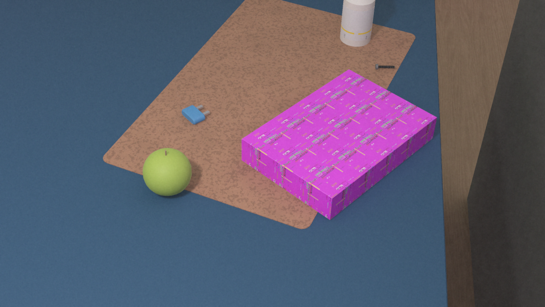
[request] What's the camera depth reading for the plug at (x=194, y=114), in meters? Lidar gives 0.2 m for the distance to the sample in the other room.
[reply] Around 1.54 m.
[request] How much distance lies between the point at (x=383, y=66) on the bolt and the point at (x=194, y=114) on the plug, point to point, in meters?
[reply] Around 0.42 m.
